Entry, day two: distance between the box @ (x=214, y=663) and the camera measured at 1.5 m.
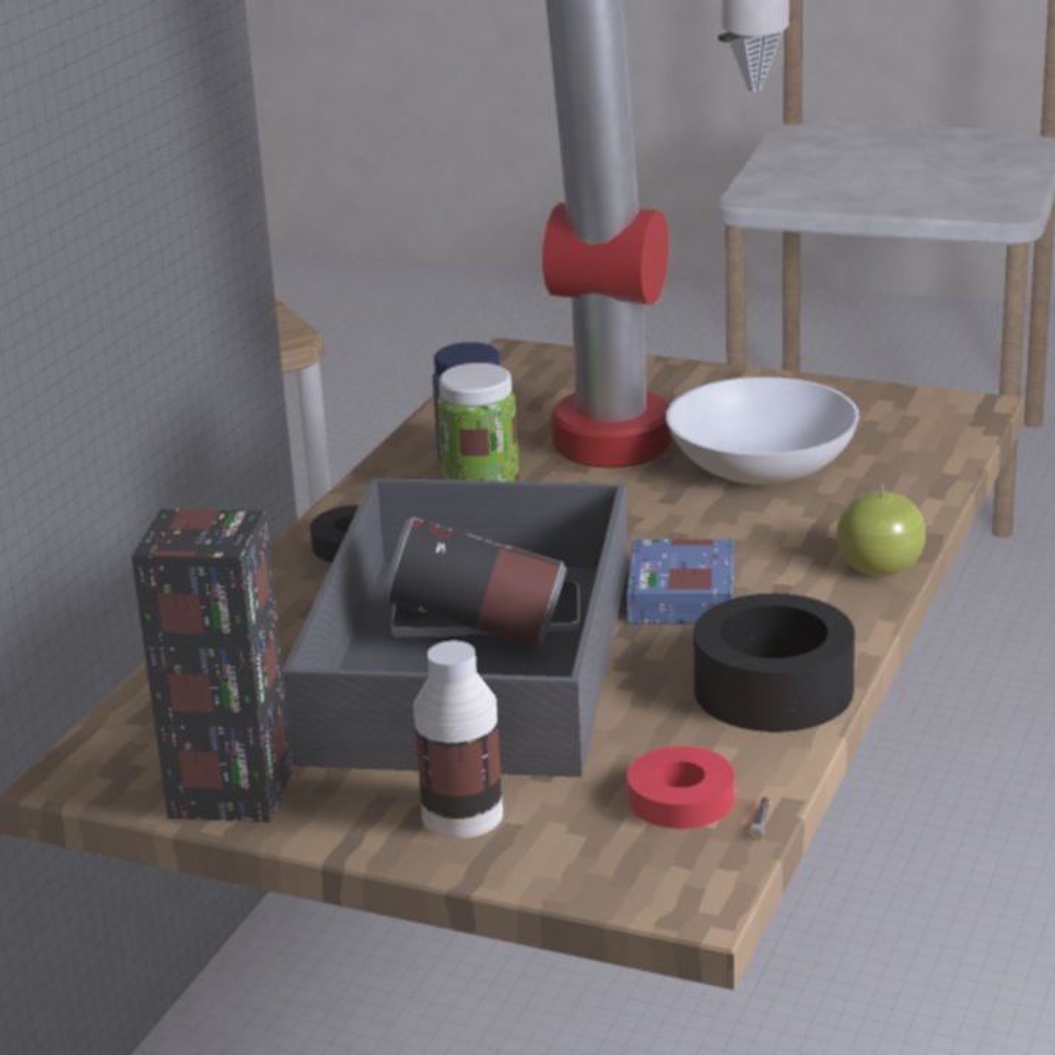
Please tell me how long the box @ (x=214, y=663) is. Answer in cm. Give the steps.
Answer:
Depth ≈ 150.0 cm, as given
Edge pixels: (196, 511), (229, 820)
Span in the image = √((229 − 196)² + (820 − 511)²) = 311 px
Focal length ≈ 2290 px
Real span = depth × span in the image / focal length = 150.0 × 311 / 2290 = 20.4 cm
